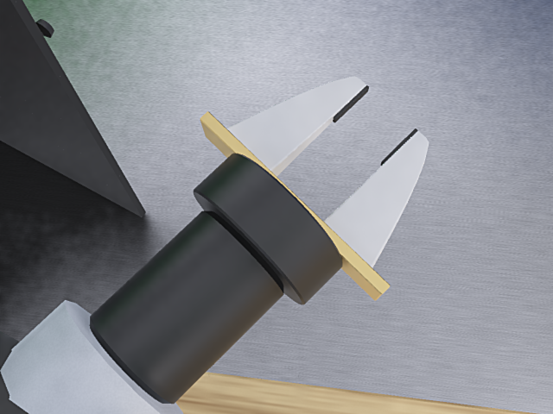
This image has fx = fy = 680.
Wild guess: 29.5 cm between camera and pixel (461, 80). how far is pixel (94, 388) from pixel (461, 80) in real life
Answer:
~133.9 cm
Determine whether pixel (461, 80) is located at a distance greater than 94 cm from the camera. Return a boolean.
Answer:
True
